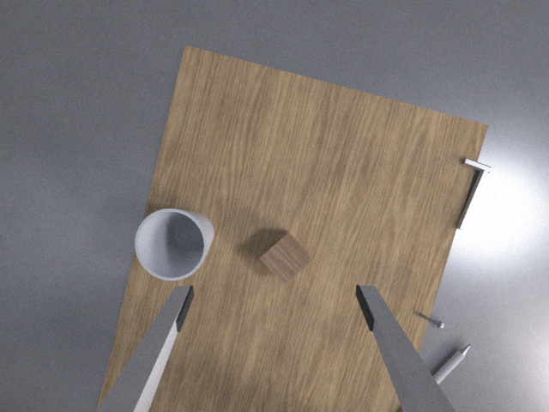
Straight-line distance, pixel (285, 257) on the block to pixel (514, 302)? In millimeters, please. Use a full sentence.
Going straight from pixel (285, 257) on the block to pixel (514, 302) covers 297 mm.
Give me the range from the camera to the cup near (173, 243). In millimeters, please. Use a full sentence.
In camera coordinates, the cup near (173, 243) has a depth of 437 mm.
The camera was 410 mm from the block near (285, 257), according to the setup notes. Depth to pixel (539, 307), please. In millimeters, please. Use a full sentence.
The distance from the camera to pixel (539, 307) is 449 mm.
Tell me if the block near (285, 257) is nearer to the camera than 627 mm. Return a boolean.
true
